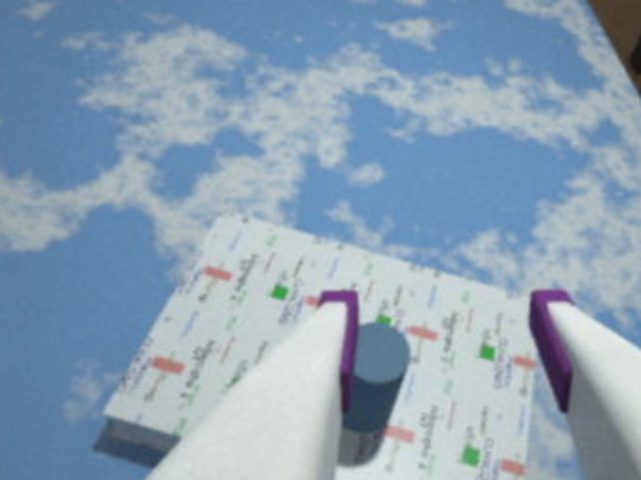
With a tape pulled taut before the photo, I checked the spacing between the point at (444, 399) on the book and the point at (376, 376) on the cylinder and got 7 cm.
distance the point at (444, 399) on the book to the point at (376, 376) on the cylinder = 7 cm.
